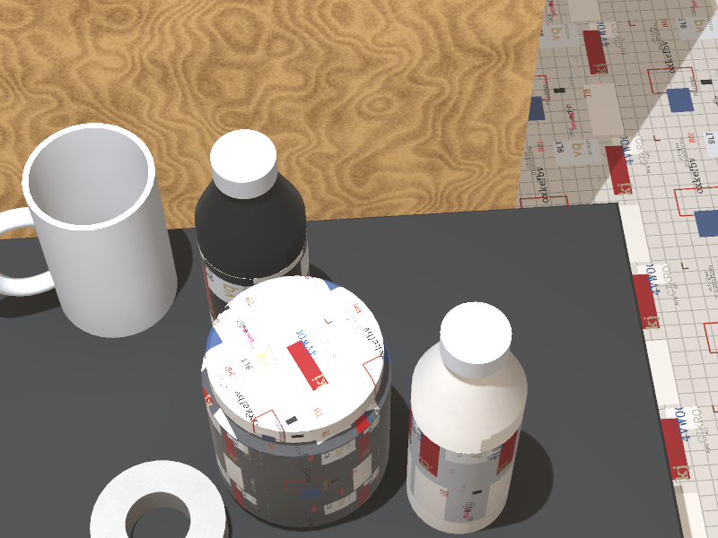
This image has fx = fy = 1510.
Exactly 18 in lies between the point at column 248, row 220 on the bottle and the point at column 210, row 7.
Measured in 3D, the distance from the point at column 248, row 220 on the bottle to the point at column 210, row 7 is 18 in.
